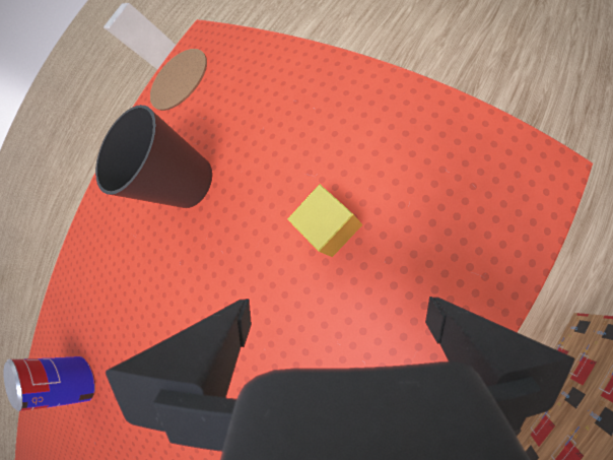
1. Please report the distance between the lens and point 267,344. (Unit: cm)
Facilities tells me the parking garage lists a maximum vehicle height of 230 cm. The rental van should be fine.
27 cm
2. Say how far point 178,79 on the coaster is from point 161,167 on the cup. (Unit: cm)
20.9 cm
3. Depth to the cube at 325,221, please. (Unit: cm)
23.4 cm
